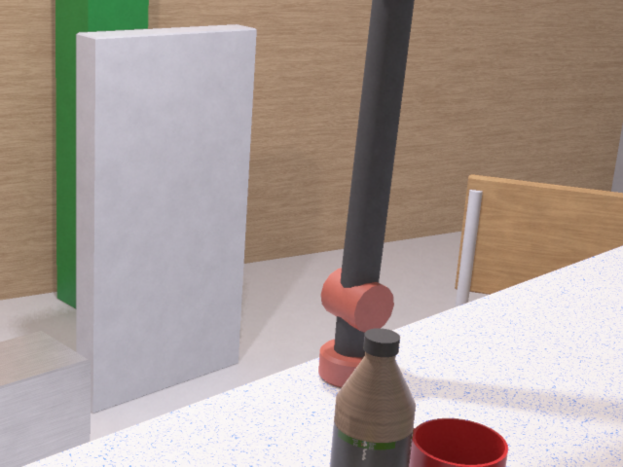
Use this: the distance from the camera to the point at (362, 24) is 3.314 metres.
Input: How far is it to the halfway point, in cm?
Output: 165.7
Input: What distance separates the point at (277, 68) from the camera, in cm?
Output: 319.3
